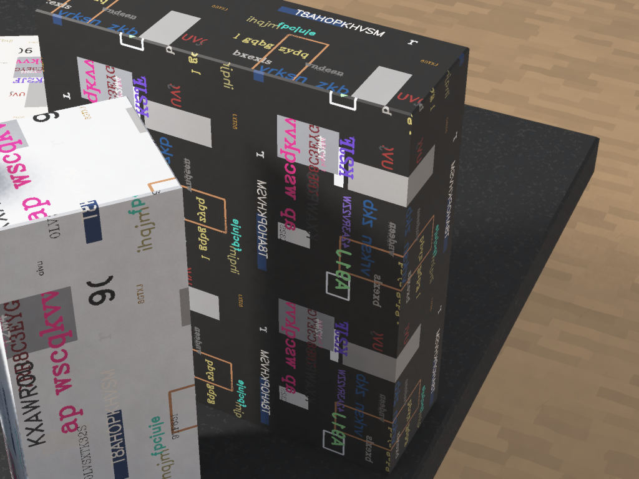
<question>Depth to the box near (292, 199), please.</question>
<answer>It's roughly 555 millimeters from the lens.</answer>
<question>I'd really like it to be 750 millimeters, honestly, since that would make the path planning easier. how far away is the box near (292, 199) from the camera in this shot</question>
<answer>Estimated at 555 millimeters.</answer>
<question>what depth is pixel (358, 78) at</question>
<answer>Estimated at 523 millimeters.</answer>
